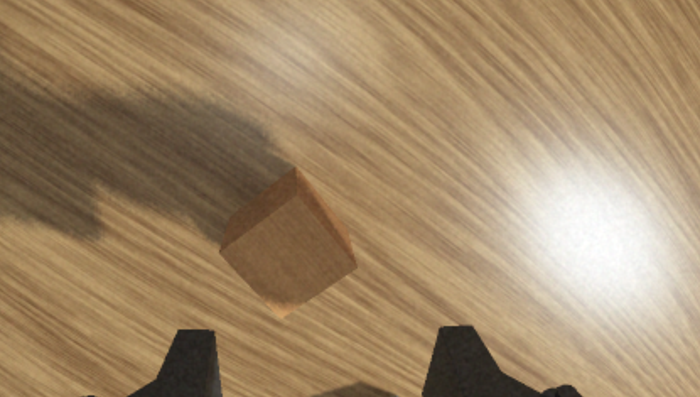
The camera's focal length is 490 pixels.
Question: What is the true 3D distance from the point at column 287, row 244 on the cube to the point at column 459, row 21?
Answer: 7.9 cm

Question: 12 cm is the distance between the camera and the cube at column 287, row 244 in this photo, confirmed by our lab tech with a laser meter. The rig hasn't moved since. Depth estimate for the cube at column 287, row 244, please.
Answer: 12 cm

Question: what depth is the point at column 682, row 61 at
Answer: 14.2 cm

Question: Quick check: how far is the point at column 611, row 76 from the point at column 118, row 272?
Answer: 17.4 cm

